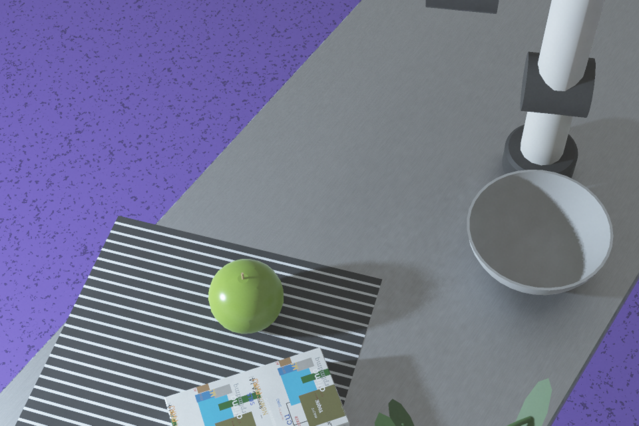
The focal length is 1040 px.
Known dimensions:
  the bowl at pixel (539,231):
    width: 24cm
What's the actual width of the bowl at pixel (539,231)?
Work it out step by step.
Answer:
Real span ~ 24.0 cm (from the question)
So the width is 24.0 cm.
